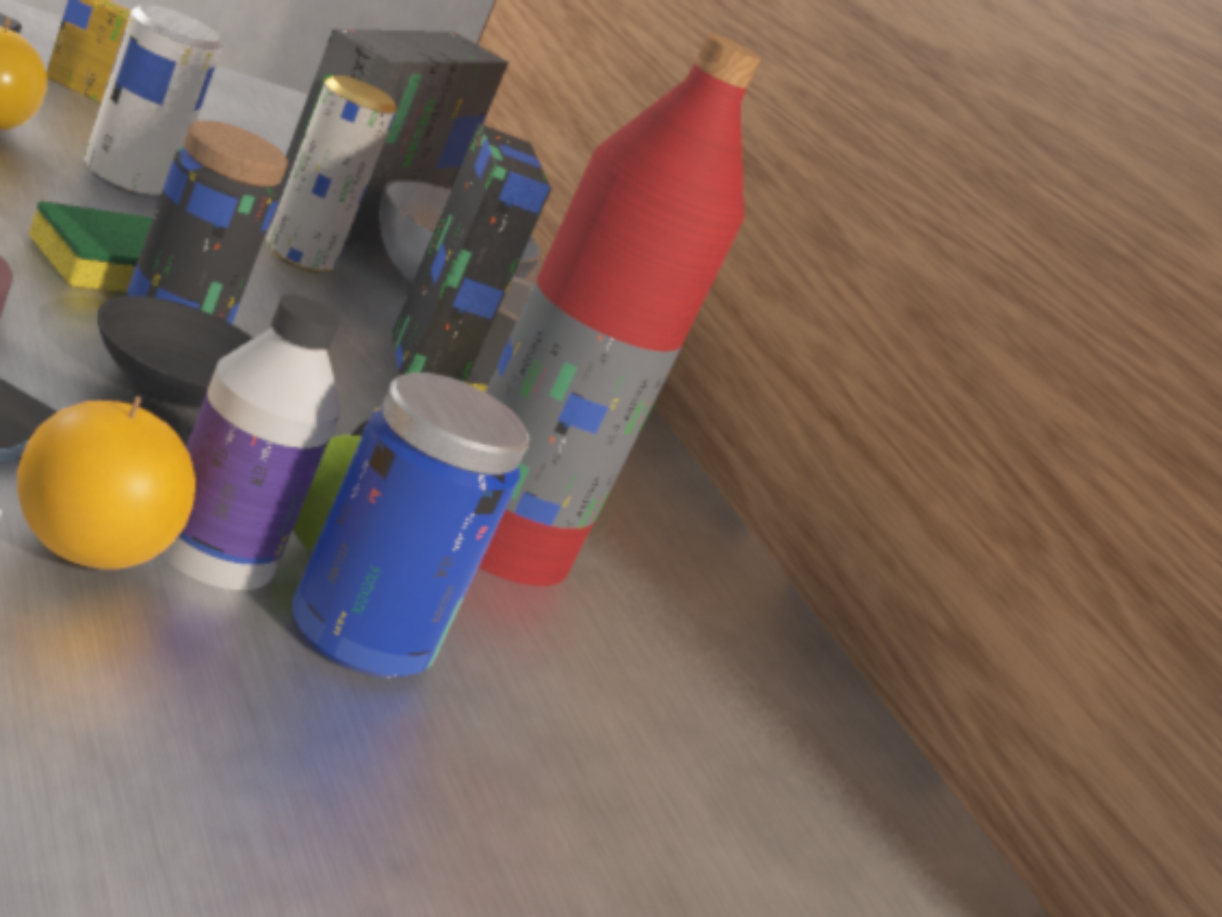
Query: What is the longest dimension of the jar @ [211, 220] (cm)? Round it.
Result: 11 cm.
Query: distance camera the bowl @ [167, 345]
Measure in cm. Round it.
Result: 107 cm.
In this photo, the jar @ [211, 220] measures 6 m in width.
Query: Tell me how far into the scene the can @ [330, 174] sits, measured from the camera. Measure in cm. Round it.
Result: 126 cm.
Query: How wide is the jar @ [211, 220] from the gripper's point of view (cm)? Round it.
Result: About 6 cm, going by the photo. Is 6 m a typo?
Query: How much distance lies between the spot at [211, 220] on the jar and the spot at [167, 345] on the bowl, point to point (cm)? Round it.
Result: 8 cm.
